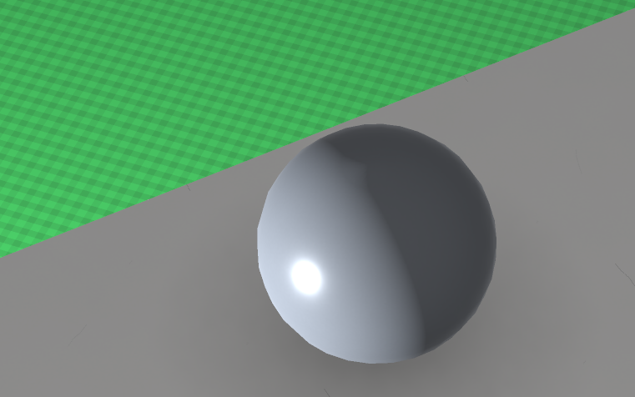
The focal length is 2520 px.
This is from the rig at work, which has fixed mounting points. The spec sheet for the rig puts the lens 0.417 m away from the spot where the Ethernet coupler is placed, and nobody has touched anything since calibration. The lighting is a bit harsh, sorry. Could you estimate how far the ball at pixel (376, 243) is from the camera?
0.667 m
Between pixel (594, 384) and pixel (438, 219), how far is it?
0.074 m
